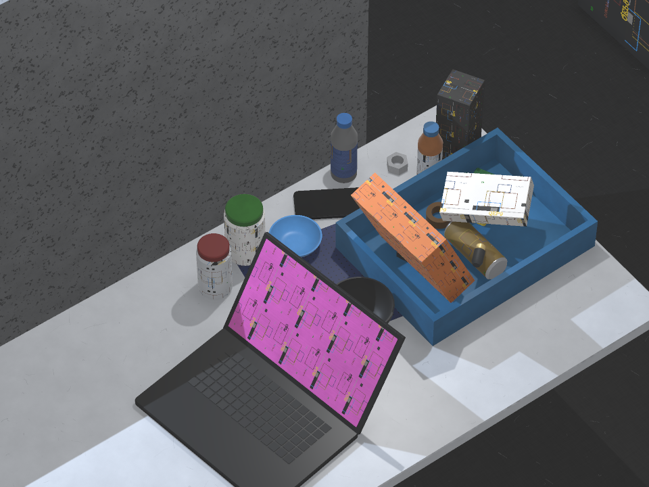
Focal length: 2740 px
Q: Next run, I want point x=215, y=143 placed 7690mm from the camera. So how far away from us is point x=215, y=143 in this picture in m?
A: 5.65 m
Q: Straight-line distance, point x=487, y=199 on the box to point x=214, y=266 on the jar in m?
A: 0.54 m
